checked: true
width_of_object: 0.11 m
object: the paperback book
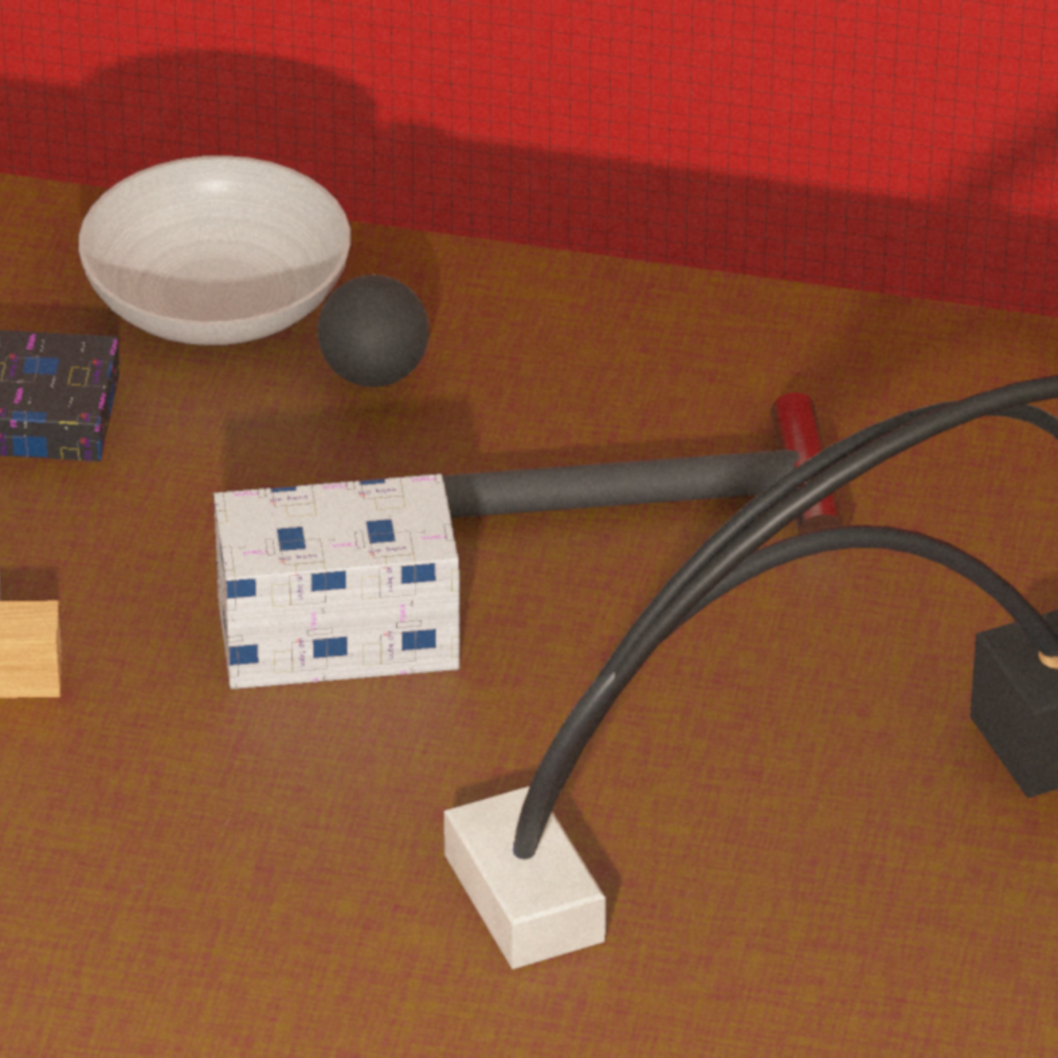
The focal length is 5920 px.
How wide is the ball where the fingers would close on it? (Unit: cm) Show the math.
Distance from the camera ≈ 350.0 cm
Endpoints: (318, 330), (428, 330)
Size in pixels = 428 − 318 = 110 px
Real size = distance from the camera × size in pixels / focal length = 350.0 × 110 / 5920 = 6.5 cm
